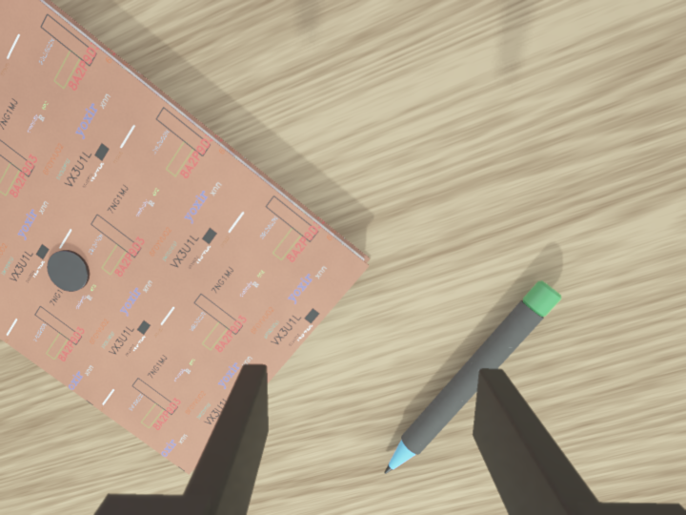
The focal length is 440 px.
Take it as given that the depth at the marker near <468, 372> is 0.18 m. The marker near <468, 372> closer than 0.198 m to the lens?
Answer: yep
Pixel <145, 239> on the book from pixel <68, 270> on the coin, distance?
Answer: 0.037 m
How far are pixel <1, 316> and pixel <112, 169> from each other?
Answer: 0.088 m
